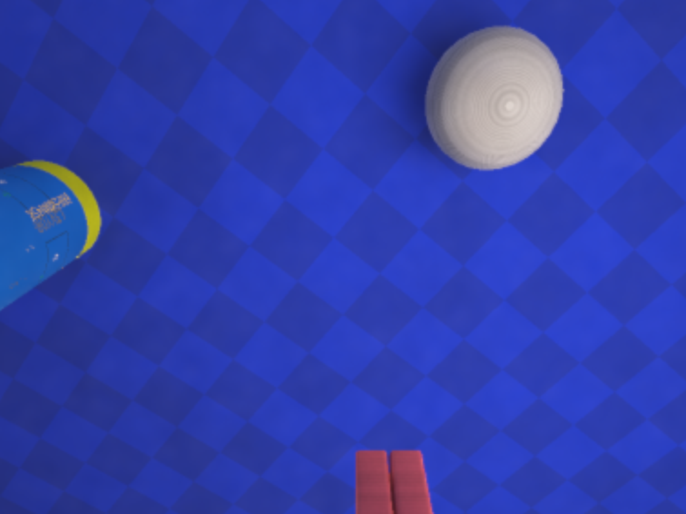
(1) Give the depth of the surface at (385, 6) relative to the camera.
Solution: Around 0.25 m.
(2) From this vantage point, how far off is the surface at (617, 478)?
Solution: 0.33 m or so.
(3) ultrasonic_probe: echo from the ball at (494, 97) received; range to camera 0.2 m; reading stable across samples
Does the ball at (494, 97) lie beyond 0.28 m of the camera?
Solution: No.
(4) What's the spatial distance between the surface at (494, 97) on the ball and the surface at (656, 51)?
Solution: I get 0.1 m.
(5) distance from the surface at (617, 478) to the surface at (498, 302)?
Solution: It comes to 0.16 m.
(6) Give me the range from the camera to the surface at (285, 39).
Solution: The camera is 0.25 m from the surface at (285, 39).
